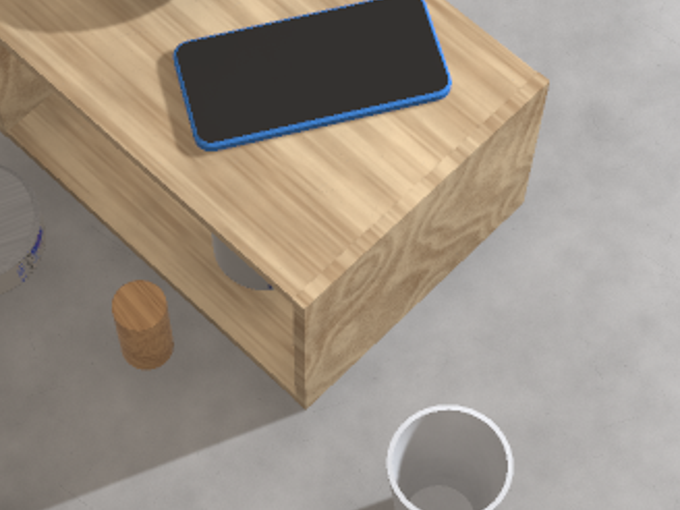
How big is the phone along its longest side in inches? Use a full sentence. The longest visible dimension of the phone is 5.9 inches.
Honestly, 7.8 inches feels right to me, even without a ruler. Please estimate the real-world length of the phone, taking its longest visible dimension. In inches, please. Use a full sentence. The span of the phone along its longest direction is 5.9 inches.
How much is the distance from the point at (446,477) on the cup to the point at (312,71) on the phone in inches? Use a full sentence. The point at (446,477) on the cup and the point at (312,71) on the phone are 10 inches apart.
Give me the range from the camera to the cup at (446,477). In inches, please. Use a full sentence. Relative to the camera, the cup at (446,477) sits at a depth of 43.5 inches.
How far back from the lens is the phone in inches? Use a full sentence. The camera sees the phone at a depth of 41.8 inches.
